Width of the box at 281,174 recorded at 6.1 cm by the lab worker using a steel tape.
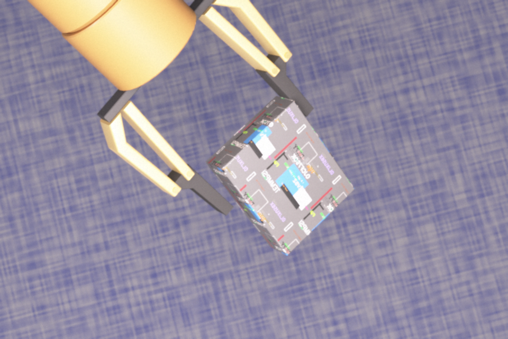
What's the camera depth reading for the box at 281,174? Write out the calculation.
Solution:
Physical size ≈ 6.1 cm (your figure)
Endpoints: (240, 207), (323, 143)
Apparent size = sqrt((323 - 240)^2 + (207 - 143)^2) = 105 px
Focal length ≈ 1050 px
Depth = focal length * physical size / apparent size = 1050 * 6.1 / 105 = 61.0 cm
